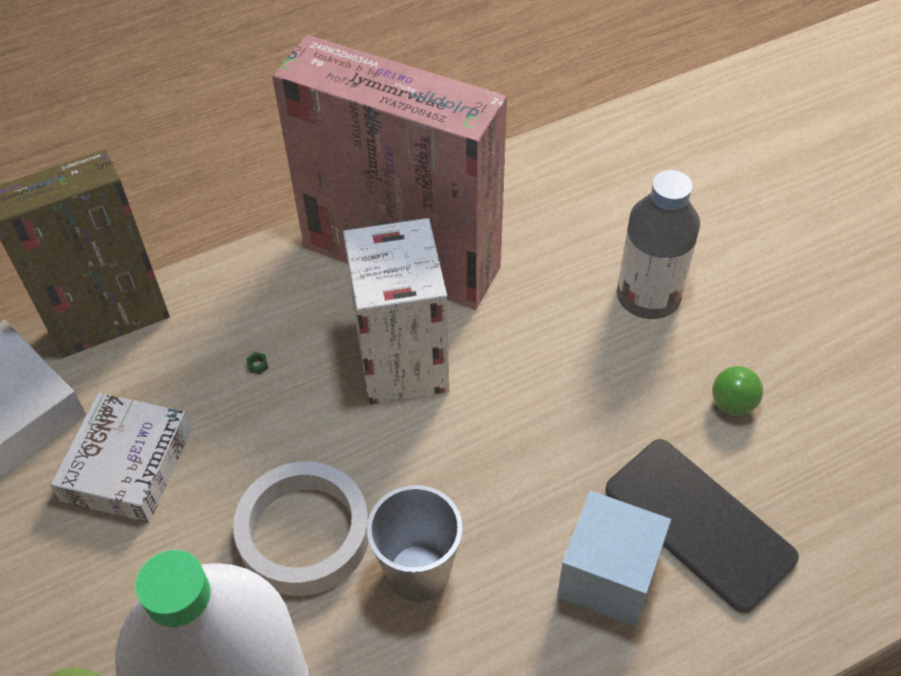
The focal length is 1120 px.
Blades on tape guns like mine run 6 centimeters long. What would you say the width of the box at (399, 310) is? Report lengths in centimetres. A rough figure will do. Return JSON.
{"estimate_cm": 7}
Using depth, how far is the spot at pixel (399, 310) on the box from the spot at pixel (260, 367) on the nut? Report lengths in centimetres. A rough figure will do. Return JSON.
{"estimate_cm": 17}
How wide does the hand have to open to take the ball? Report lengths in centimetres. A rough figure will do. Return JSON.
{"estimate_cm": 4}
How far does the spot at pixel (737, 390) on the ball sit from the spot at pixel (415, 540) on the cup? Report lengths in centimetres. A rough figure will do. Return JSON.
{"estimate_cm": 28}
